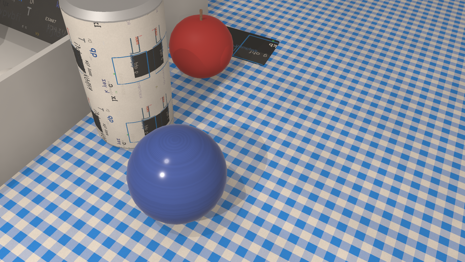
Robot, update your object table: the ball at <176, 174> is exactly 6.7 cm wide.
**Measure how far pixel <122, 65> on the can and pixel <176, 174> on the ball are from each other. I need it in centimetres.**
9

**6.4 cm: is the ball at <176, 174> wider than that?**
Yep

